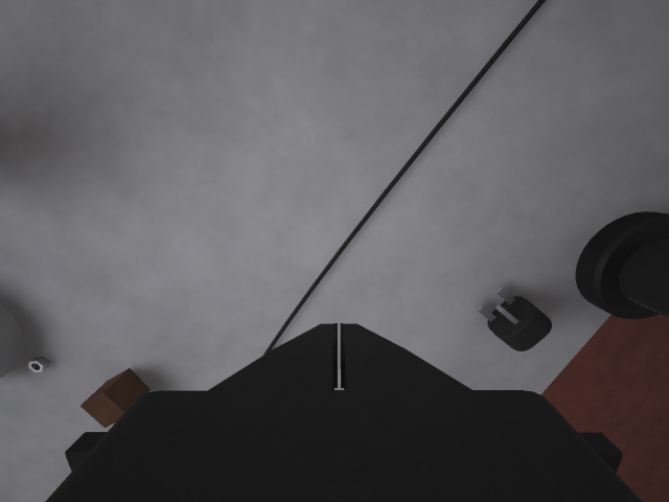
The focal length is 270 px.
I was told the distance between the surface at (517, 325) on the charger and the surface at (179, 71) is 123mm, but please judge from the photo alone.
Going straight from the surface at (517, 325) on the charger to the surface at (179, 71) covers 322mm.
